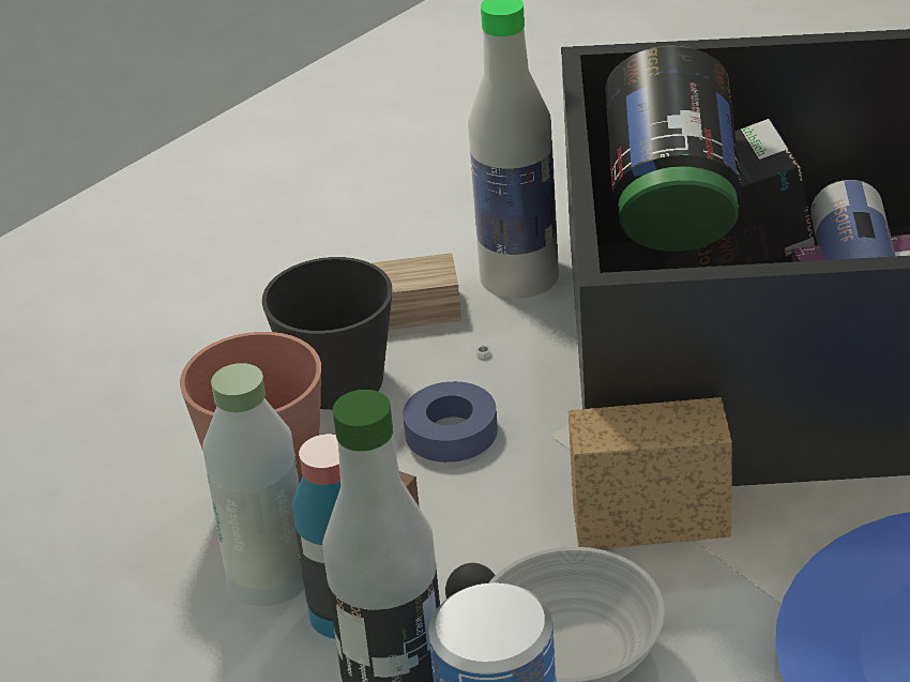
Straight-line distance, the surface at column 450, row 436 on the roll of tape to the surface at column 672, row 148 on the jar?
about 24.3 centimeters

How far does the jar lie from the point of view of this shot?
about 137.8 centimeters

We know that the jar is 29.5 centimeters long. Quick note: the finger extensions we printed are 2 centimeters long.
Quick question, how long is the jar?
29.5 centimeters

